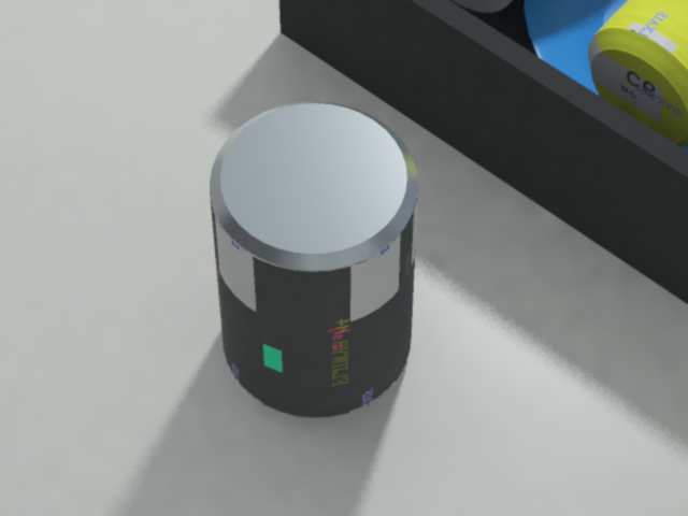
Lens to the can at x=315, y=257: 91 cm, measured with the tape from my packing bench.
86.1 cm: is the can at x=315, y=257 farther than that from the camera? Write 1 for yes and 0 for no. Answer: 1
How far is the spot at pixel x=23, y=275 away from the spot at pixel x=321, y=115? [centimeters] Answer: about 19.7 cm
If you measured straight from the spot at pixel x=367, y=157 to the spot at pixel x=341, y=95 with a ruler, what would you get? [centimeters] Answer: about 19.3 cm
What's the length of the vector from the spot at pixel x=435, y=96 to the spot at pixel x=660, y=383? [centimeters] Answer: about 18.2 cm
